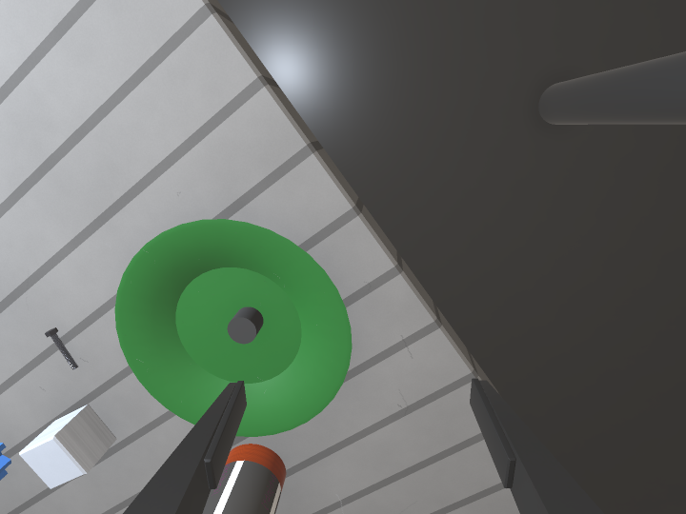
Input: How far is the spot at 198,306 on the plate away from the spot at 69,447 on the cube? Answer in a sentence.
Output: It comes to 0.127 m.
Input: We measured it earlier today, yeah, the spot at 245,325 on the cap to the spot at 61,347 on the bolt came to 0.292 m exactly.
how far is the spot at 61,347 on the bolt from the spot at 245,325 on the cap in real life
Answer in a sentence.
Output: It comes to 0.292 m.
